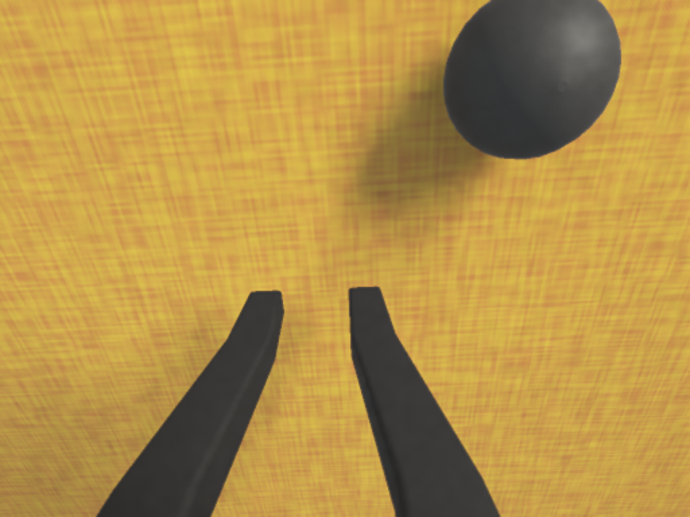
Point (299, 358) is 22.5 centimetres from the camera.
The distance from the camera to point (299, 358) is 22.5 centimetres.
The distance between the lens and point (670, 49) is 15.1 centimetres.
